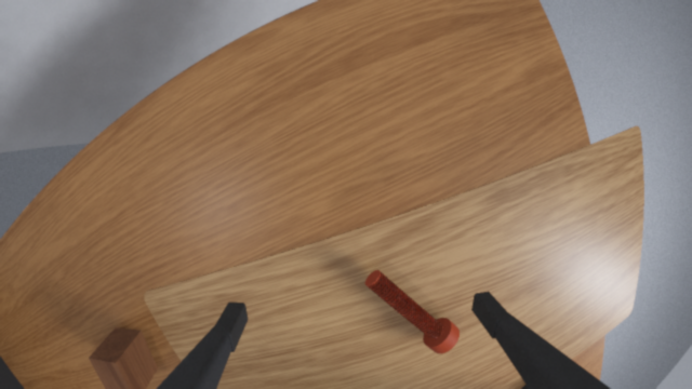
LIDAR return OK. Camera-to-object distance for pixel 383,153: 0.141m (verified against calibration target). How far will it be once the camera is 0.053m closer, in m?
0.088m.
